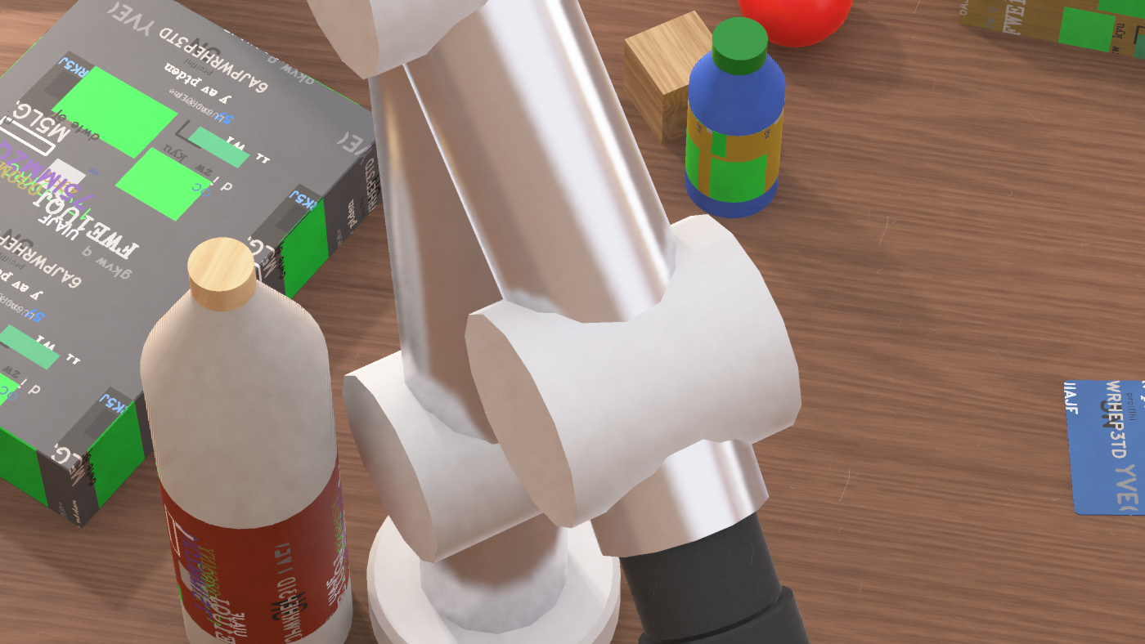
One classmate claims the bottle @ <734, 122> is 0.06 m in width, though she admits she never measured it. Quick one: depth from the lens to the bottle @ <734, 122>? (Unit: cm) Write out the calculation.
Physical size ≈ 5.2 cm
Opposite edges: (687, 115), (781, 120)
Apparent size = √((781 - 687)² + (120 - 115)²) = 94 px
Focal length ≈ 3580 px
Depth = focal length · physical size / apparent size = 3580 · 5.2 / 94 = 198.0 cm
